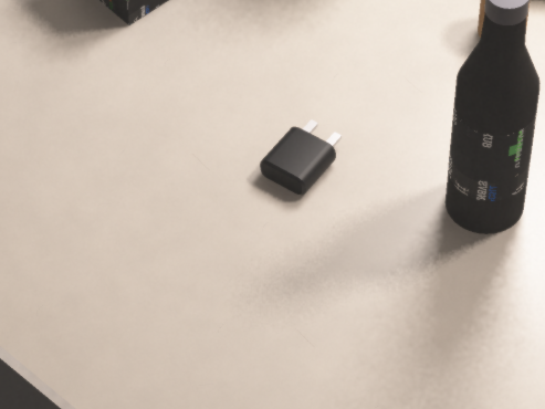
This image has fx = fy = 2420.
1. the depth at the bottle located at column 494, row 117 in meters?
approximately 1.72 metres
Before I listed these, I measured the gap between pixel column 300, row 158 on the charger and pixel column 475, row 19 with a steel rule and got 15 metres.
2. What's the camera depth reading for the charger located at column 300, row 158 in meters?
approximately 1.85 metres
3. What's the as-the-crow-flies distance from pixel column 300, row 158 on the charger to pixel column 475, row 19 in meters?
That 15 metres doesn't fit this picture. I'd estimate 0.22 metres.
